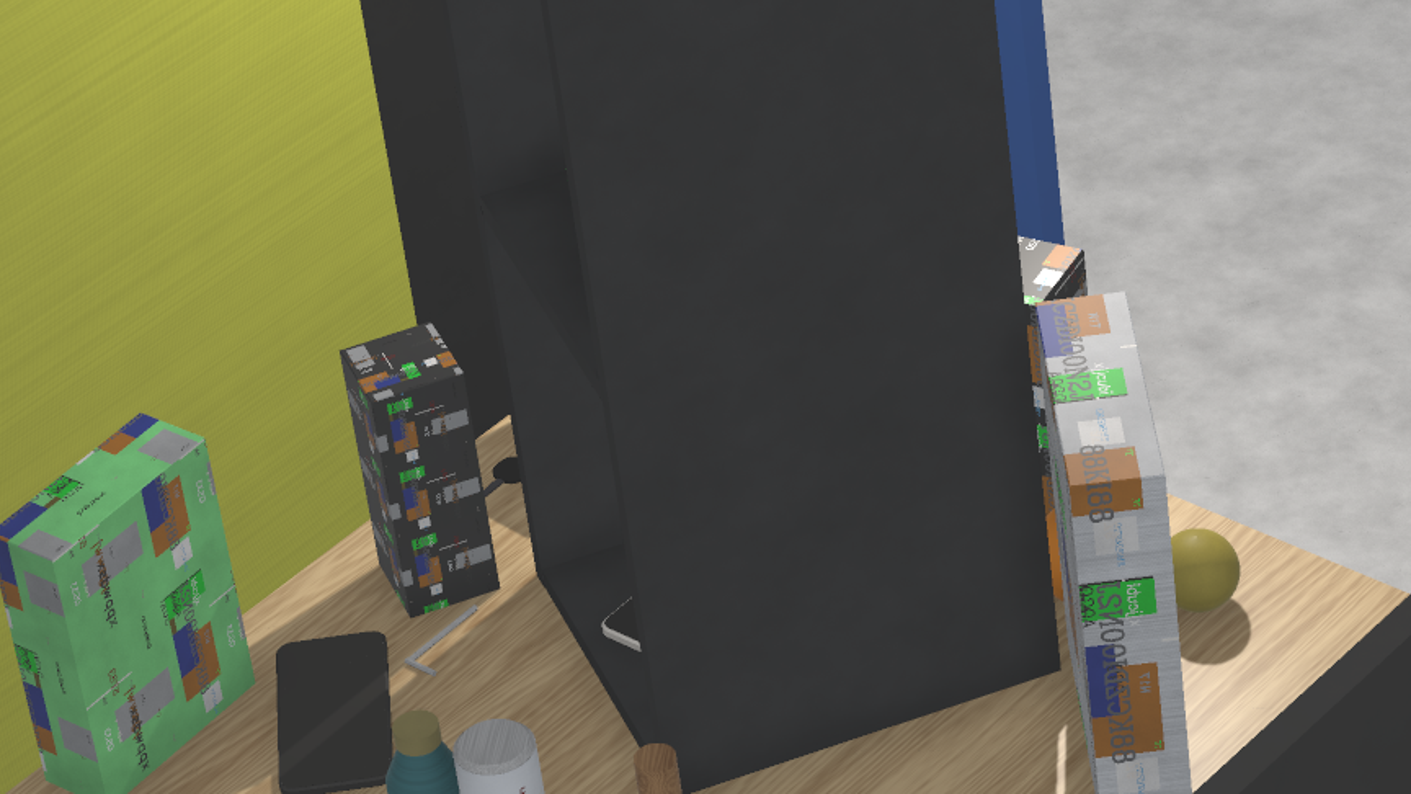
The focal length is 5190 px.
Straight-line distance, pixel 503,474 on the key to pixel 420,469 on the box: 0.19 m.
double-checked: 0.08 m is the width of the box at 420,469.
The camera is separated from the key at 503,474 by 3.73 m.
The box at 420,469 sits 3.55 m from the camera.
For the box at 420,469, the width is 0.08 m.
